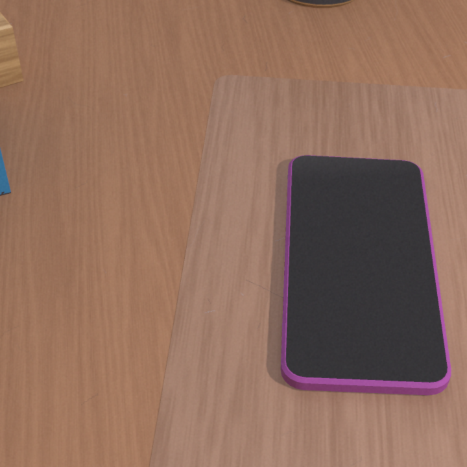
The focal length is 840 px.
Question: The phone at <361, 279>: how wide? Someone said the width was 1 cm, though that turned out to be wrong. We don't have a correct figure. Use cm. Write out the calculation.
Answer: Depth ≈ 40.5 cm
Endpoints: (284, 272), (437, 277)
Size in the image = √((437 − 284)² + (277 − 272)²) = 153 px
Actual size = depth × size in the image ÷ focal length = 40.5 × 153 ÷ 840 = 7.4 cm
